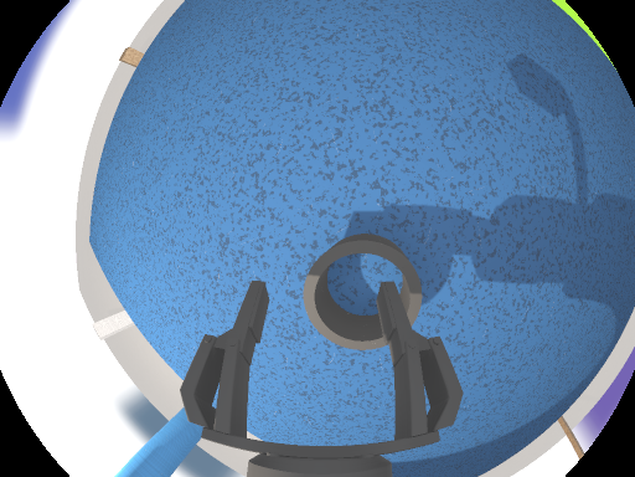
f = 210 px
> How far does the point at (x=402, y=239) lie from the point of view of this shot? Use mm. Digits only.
190
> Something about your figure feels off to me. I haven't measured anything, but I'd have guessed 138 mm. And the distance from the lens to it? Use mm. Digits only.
190
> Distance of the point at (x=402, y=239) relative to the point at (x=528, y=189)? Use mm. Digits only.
163
